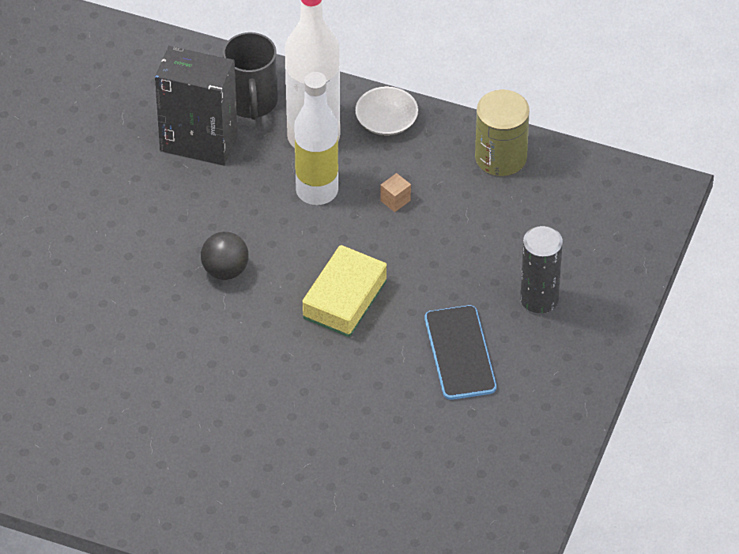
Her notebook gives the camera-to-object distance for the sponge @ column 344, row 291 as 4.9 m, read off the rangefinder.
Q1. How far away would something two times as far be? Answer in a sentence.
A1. That comes to 9.8 m.

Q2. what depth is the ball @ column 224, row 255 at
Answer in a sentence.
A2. The camera is separated from the ball @ column 224, row 255 by 4.91 m.

